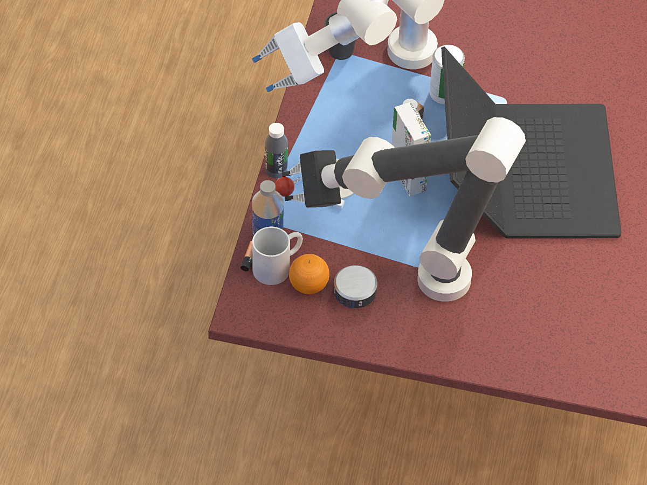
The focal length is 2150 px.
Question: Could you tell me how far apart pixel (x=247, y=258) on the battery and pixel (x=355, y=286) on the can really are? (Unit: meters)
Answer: Between pixel (x=247, y=258) on the battery and pixel (x=355, y=286) on the can, the distance is 0.2 m.

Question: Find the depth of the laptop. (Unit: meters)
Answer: In camera coordinates, the laptop has a depth of 4.4 m.

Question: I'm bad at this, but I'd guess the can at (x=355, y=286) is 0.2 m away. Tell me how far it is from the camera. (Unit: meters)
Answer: The can at (x=355, y=286) has a depth from the camera of 4.2 m.

